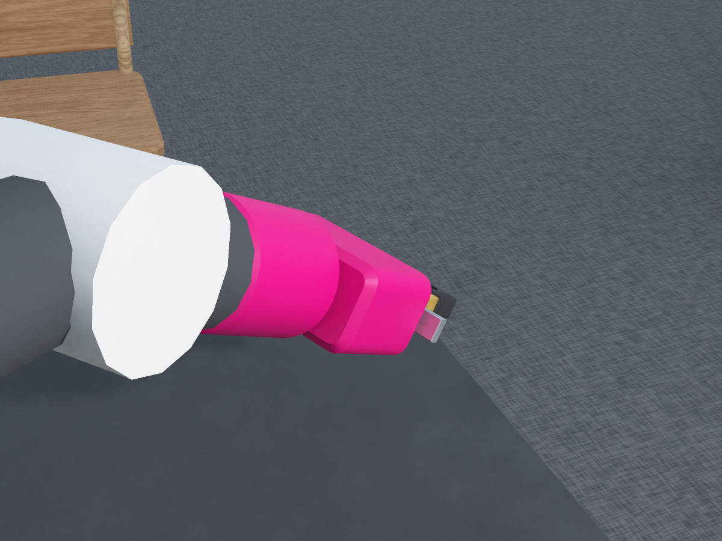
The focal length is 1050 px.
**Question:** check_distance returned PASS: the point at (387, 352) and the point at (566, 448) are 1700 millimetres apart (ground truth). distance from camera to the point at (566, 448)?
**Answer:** Approx. 2236 millimetres

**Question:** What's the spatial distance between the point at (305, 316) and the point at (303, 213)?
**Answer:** Approx. 58 millimetres

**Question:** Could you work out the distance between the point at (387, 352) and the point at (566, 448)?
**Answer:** 1700 millimetres

